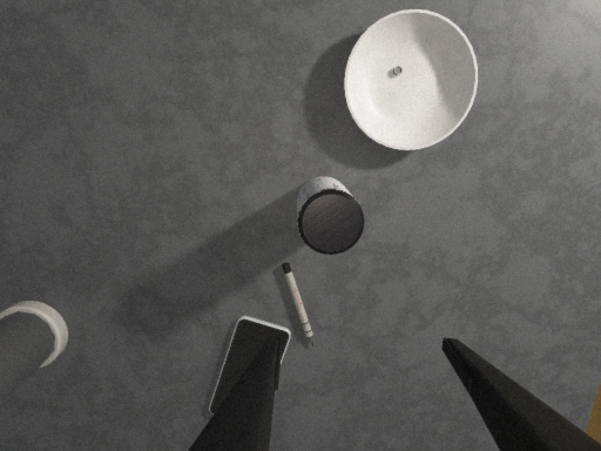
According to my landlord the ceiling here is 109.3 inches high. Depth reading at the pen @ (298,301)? 21.7 inches
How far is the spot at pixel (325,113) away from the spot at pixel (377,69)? 3 inches
